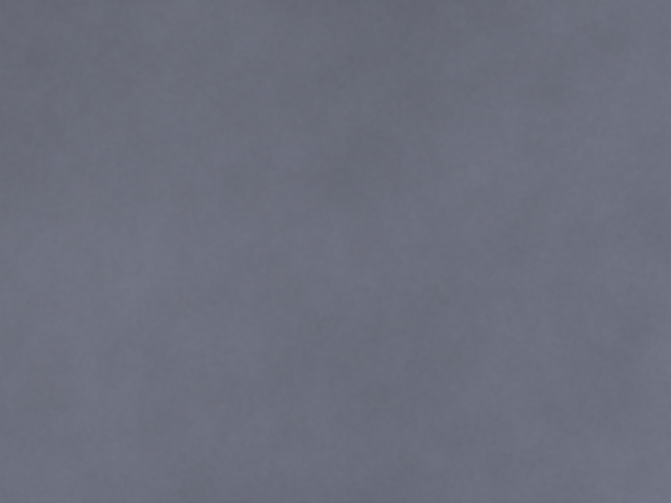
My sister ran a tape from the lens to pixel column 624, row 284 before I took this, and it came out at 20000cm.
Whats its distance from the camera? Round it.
About 64cm, going by the photo. Is 20000cm a typo?
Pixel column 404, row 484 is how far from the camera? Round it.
64cm
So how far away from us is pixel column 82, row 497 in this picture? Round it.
62cm
